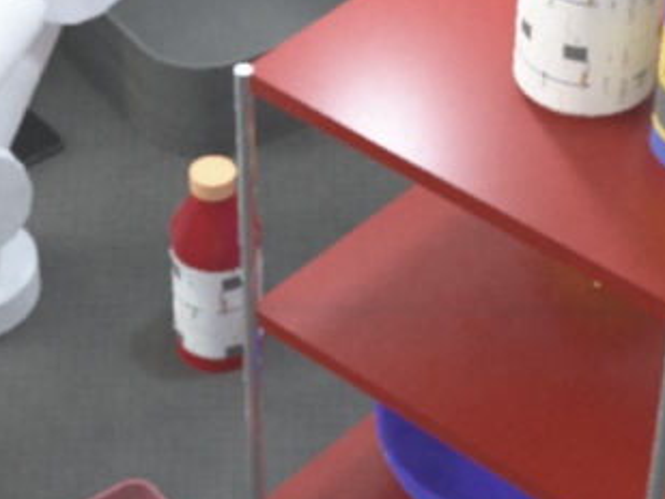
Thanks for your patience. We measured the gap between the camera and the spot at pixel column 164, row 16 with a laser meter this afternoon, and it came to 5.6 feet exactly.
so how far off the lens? 5.6 feet
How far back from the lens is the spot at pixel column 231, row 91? About 5.1 feet
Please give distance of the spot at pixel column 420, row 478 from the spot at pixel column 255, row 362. About 0.5 feet
